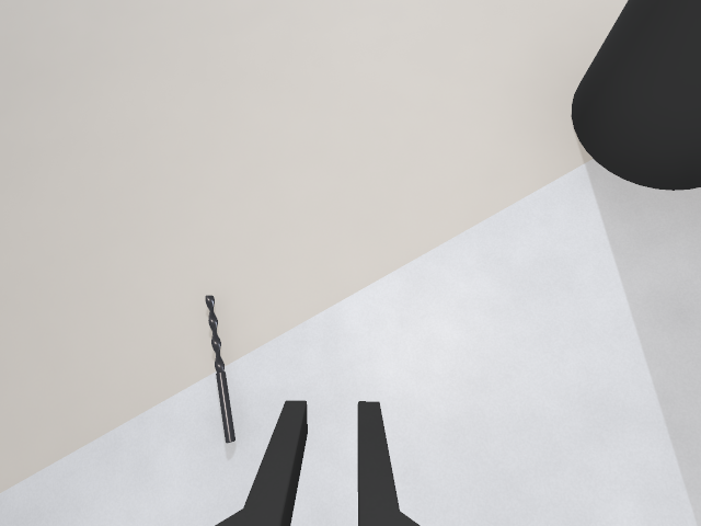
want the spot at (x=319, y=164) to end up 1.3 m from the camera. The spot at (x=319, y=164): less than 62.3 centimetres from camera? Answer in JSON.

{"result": true}

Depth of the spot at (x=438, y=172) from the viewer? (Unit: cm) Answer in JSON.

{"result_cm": 17.7}

